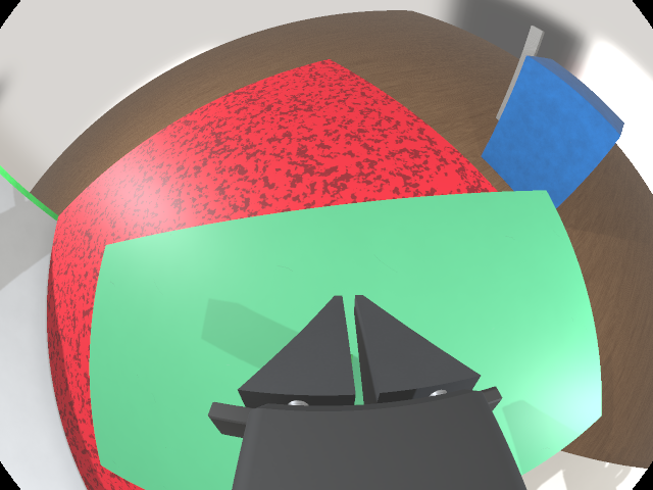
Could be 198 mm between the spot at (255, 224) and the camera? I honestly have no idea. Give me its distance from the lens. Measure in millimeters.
Its depth is about 260 mm.
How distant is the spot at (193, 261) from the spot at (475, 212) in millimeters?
That's roughly 329 mm.
